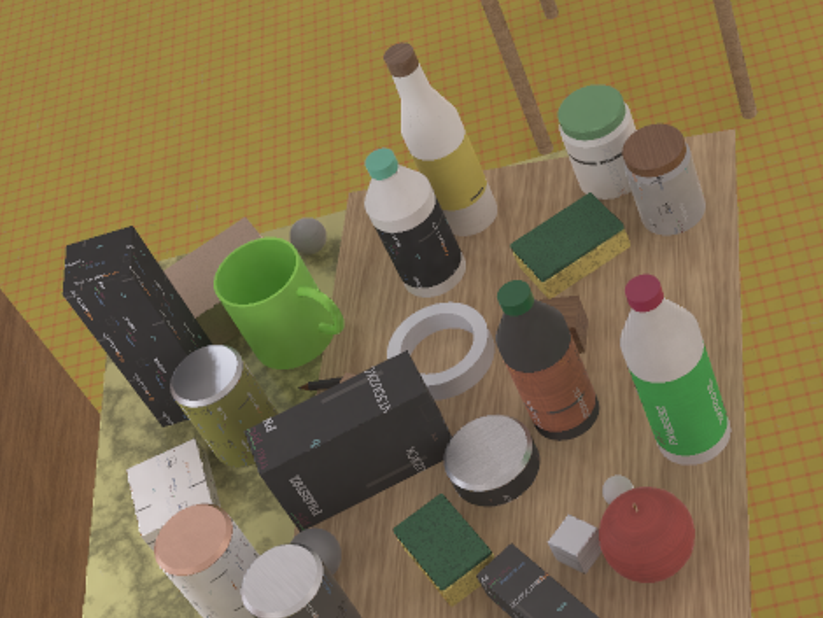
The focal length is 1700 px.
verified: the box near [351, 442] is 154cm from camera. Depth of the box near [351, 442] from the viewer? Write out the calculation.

Depth ≈ 154.0 cm, as given
No estimate is needed, so the answer is 154.0 cm.
